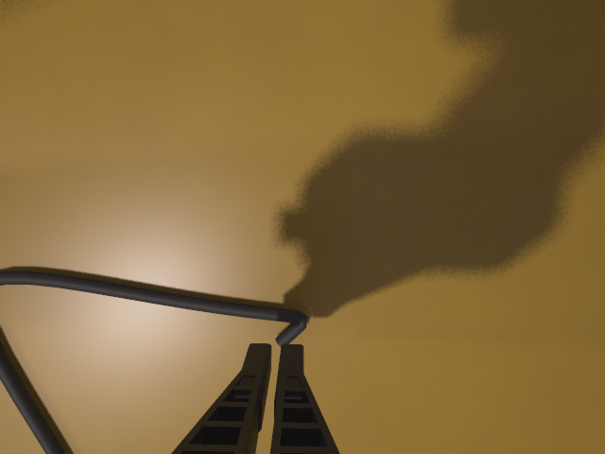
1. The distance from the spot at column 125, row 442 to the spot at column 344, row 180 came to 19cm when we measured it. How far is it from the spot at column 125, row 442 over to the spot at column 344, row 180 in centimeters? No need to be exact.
19cm.
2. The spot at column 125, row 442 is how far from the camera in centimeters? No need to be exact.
~20cm.
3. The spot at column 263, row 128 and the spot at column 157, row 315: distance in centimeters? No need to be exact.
~11cm.
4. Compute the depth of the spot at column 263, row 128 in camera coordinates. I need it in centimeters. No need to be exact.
~18cm.
